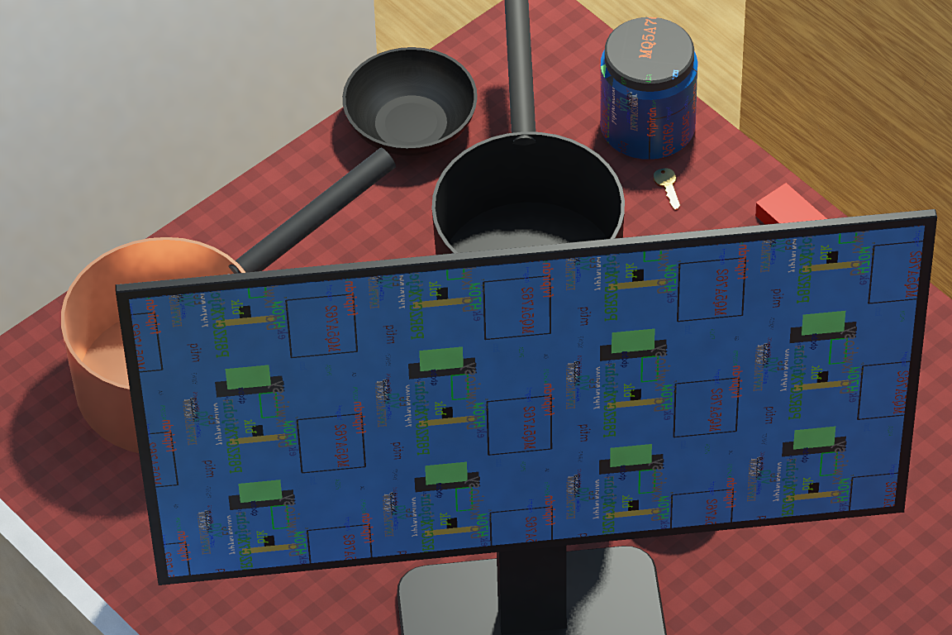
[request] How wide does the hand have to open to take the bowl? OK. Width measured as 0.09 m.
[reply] 0.09 m
